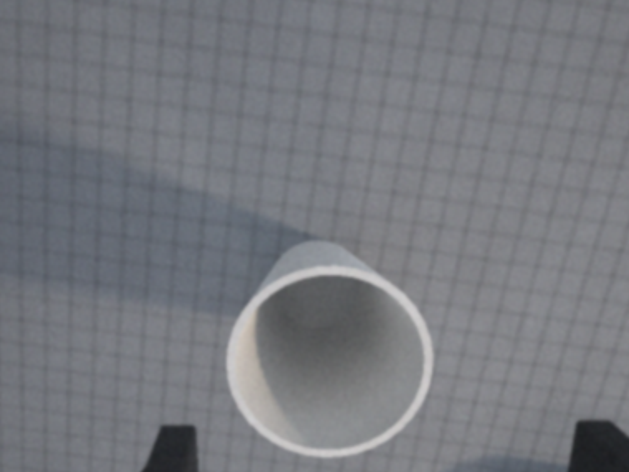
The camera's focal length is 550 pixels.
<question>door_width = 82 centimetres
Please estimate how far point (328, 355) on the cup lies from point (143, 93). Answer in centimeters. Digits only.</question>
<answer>16.3</answer>
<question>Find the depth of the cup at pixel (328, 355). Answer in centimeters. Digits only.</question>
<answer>27.6</answer>
